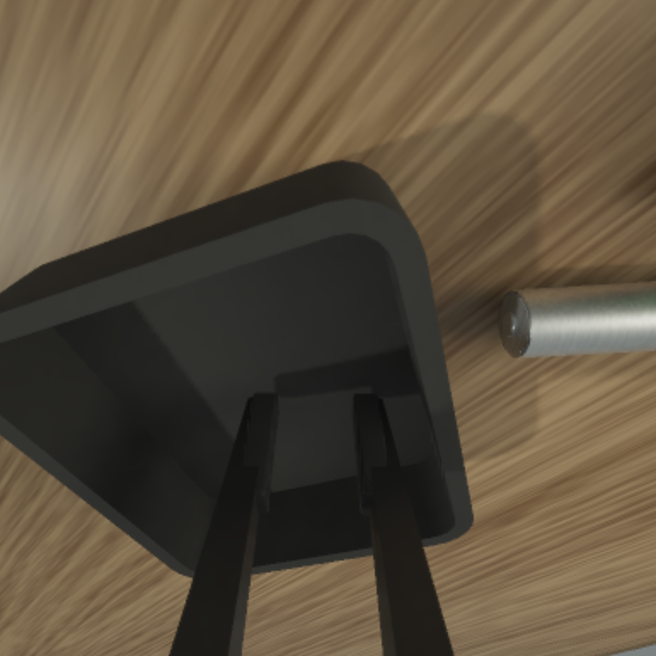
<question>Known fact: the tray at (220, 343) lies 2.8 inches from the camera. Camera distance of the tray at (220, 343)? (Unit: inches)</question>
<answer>2.8 inches</answer>
